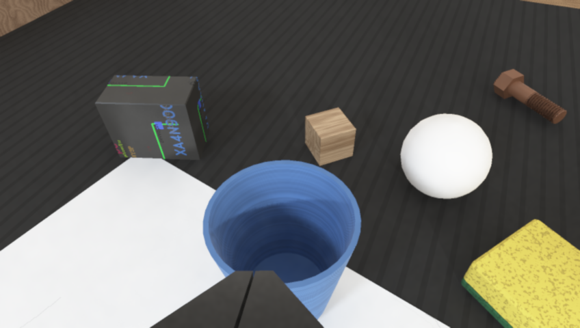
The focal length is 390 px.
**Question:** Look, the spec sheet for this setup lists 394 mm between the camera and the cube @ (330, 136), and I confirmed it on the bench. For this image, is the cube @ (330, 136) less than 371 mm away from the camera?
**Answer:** nope

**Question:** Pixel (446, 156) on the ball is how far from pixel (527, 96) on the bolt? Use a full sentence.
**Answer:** The direct distance between pixel (527, 96) on the bolt and pixel (446, 156) on the ball works out to 215 mm.

